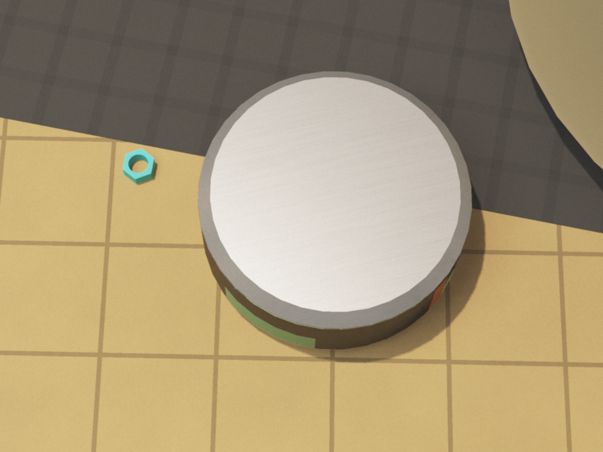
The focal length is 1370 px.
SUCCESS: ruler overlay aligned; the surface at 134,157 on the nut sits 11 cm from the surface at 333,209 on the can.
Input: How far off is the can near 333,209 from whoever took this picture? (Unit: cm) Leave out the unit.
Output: 58.5
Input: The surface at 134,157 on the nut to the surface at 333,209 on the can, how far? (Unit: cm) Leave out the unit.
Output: 11
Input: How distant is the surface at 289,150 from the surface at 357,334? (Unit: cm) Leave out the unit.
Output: 8.5
